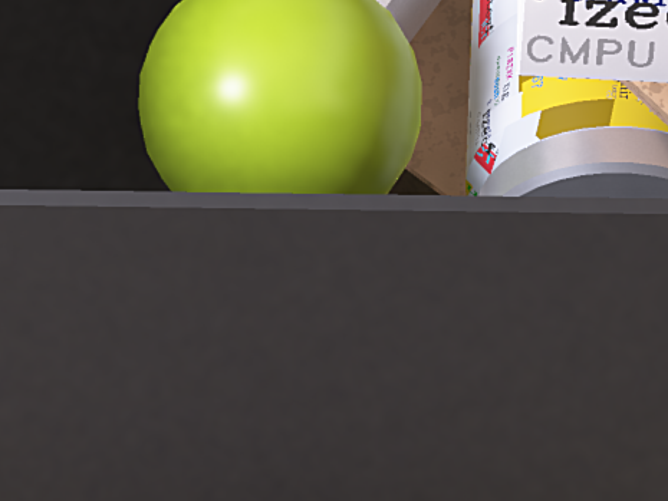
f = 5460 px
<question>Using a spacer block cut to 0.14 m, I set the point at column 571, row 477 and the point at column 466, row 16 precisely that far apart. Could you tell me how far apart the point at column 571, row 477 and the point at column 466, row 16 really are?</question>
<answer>0.14 m</answer>
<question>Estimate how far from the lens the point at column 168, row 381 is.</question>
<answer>1.09 m</answer>
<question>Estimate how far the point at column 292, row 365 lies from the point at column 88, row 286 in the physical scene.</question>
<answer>0.05 m</answer>
